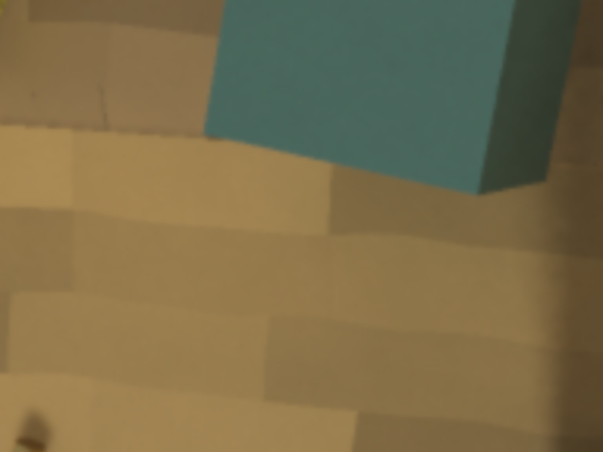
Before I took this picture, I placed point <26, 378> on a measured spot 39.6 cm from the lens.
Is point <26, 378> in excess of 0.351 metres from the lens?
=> yes
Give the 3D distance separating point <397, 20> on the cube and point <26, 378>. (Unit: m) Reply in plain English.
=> 0.16 metres
